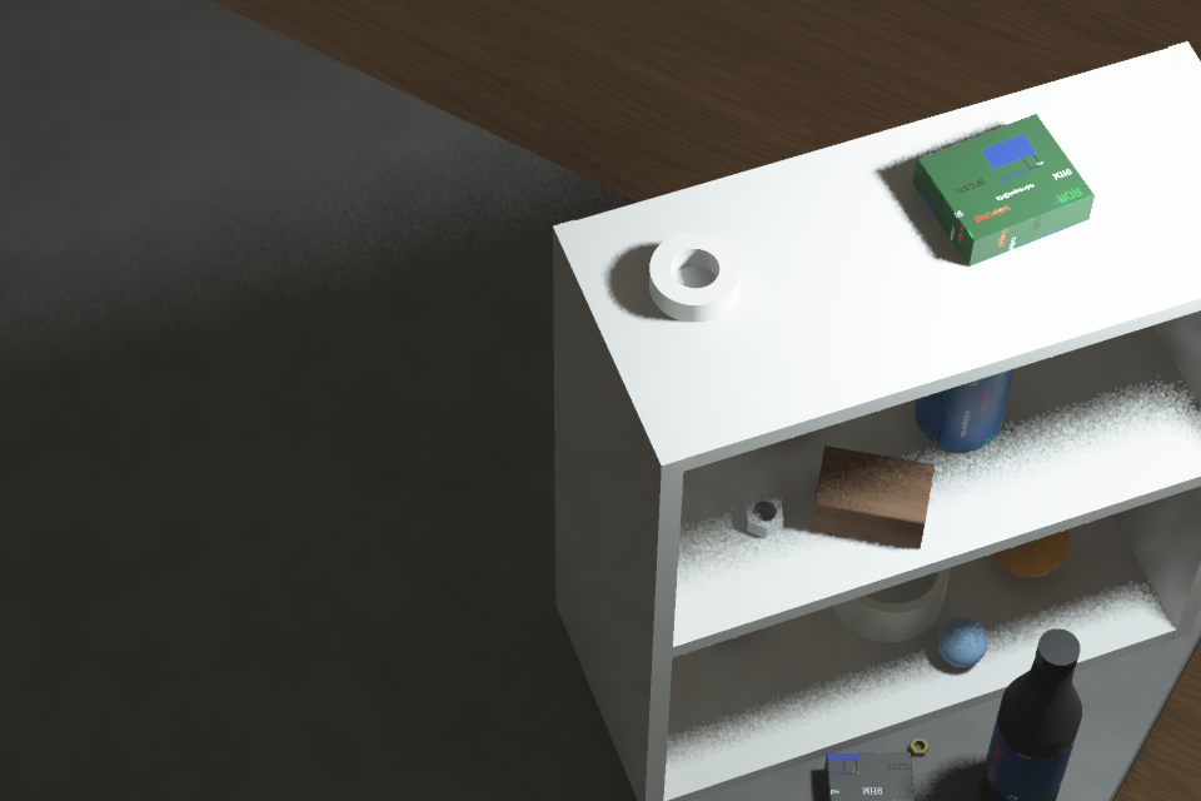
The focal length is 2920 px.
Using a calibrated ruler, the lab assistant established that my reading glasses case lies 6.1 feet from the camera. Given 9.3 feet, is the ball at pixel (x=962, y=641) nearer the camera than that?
yes
